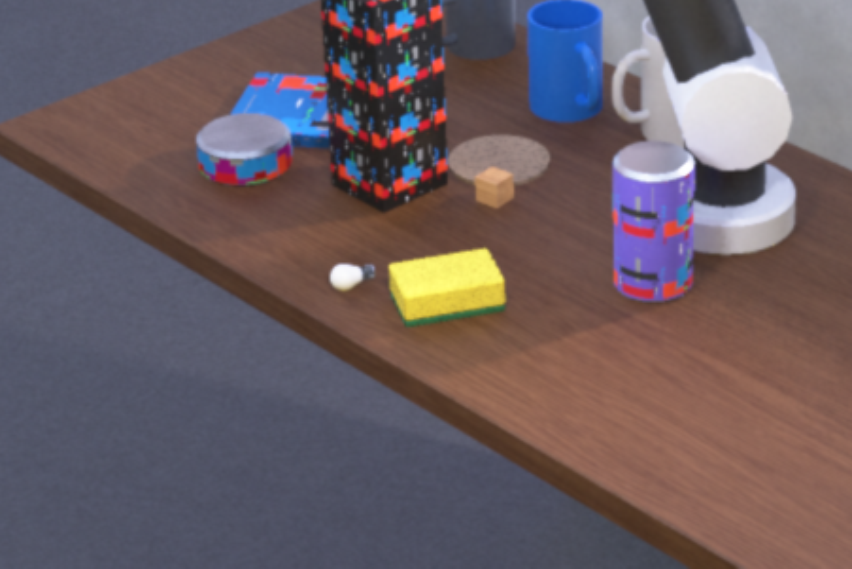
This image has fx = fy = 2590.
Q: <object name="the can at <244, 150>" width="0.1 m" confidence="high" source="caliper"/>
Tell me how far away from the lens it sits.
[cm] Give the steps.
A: True span ≈ 10.0 cm (your figure)
Endpoints: (197, 150), (289, 150)
Apparent span = 289 − 197 = 92 px
Depth = focal length × true span / apparent span = 2590 × 10.0 / 92 = 281.5 cm
